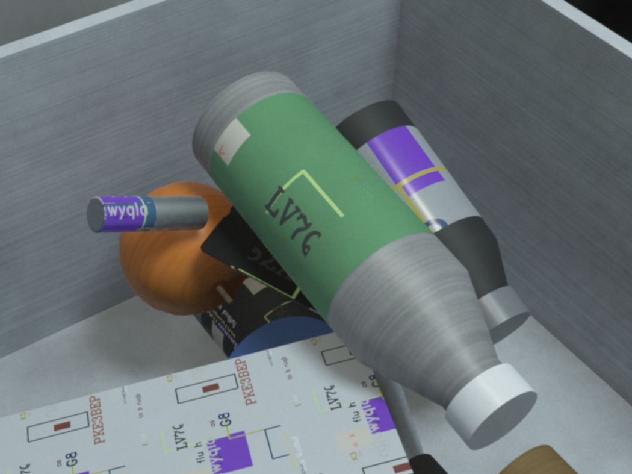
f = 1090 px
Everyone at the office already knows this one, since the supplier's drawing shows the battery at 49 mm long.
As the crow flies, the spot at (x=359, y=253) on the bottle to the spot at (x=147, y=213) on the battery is 86 mm.
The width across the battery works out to 13 mm.
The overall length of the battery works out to 49 mm.
